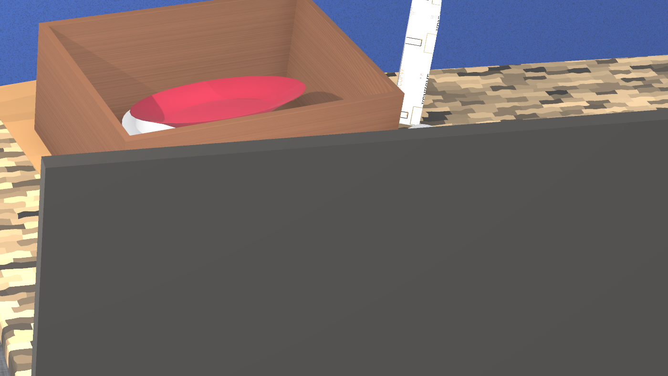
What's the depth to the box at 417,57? 2.43 meters
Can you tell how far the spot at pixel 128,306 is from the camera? 1.74 meters
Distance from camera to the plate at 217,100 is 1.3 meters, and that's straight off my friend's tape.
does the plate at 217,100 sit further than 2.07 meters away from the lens No
